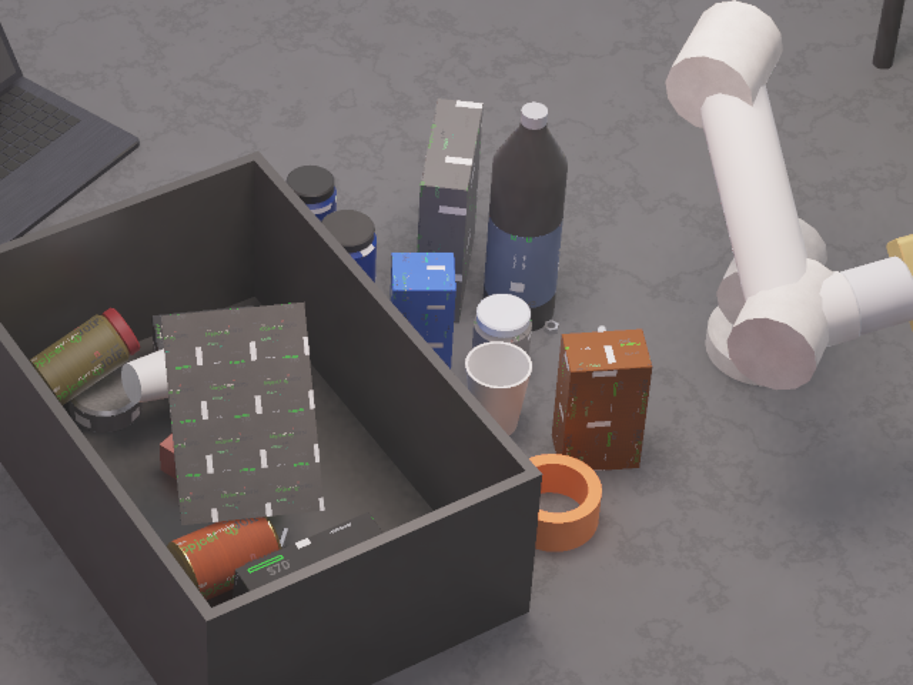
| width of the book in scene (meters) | 0.15 |
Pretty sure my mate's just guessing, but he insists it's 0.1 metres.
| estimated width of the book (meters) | 0.15 |
